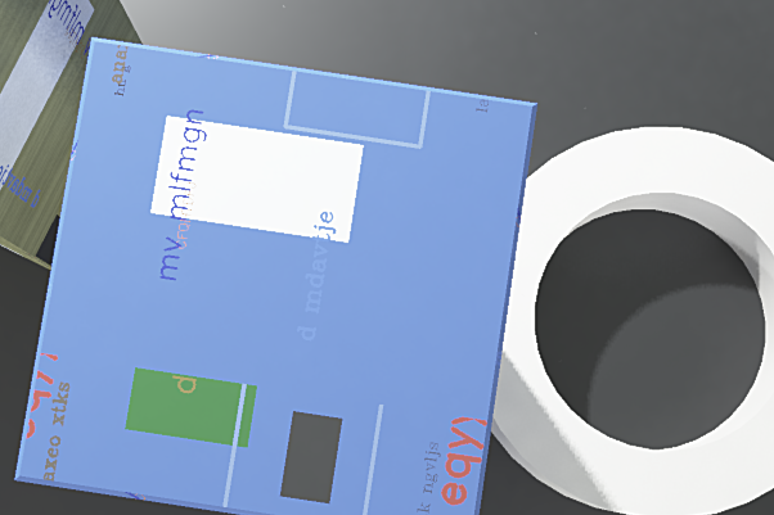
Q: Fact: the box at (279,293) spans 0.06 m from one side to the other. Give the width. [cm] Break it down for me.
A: Real size ≈ 6.0 cm (your figure)
So the width is 6.0 cm.
